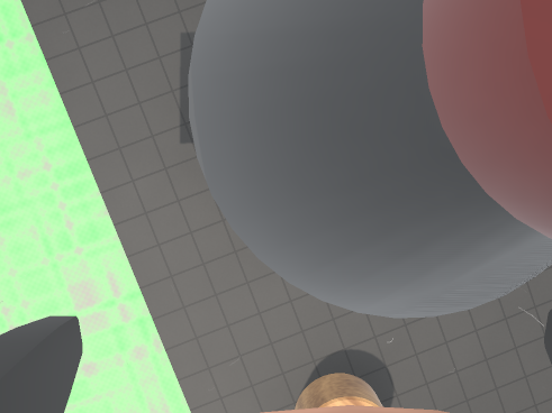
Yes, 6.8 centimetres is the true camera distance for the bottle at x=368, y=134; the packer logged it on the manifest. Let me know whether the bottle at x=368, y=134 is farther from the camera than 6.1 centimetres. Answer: yes
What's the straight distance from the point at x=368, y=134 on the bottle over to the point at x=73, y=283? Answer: 26.5 centimetres
